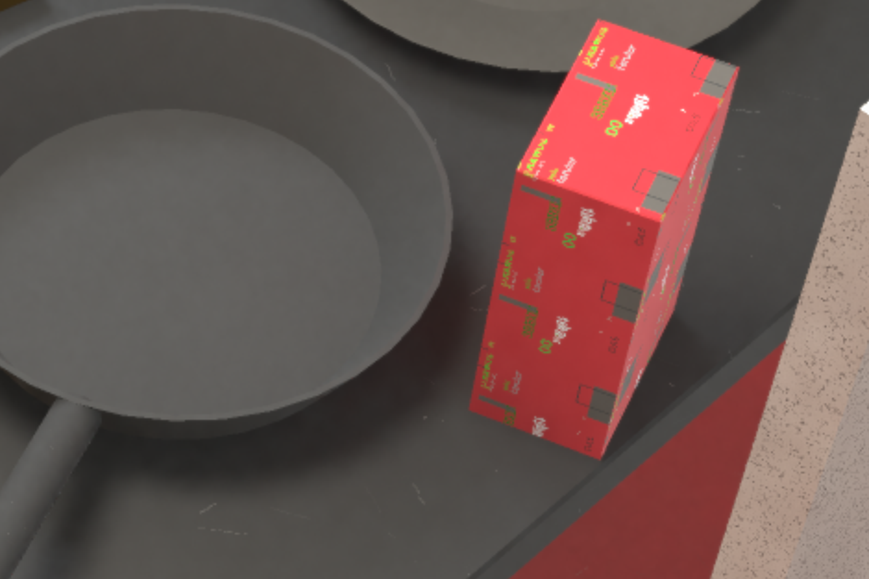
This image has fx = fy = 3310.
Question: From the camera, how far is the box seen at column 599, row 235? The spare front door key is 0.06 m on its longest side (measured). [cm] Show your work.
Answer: True size ≈ 17.8 cm
Opposite edges: (542, 436), (649, 38)
Size in pixels = √((649 − 542)² + (436 − 38)²) = 412 px
Distance = focal length × true size ÷ size in pixels = 3310 × 17.8 ÷ 412 = 143.0 cm
